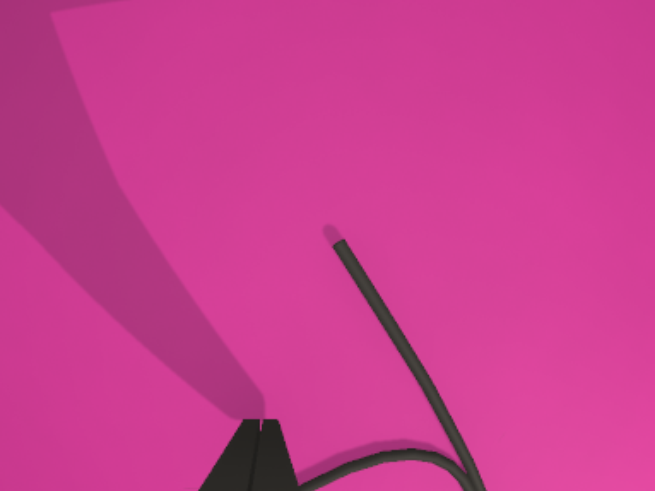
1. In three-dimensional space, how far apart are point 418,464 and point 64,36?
Straight line: 16.8 cm.
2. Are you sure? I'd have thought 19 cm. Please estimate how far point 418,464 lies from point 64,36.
I get 16.8 cm.
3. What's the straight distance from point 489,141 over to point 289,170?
Around 5.5 cm, point to point.
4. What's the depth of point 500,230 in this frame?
Maybe 11.6 cm.
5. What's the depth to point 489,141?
Around 11.3 cm.
